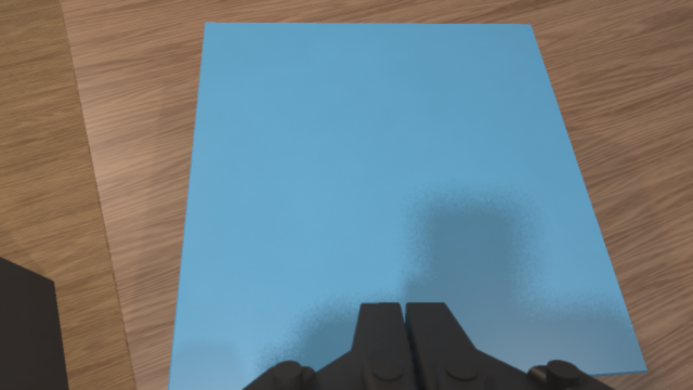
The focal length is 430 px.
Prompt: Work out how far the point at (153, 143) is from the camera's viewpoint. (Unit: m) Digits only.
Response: 0.306

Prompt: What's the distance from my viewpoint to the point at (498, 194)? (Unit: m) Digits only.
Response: 0.22

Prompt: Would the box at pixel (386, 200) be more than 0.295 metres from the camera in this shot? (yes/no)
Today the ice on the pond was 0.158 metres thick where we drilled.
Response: no

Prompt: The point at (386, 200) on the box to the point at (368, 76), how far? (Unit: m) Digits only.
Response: 0.079

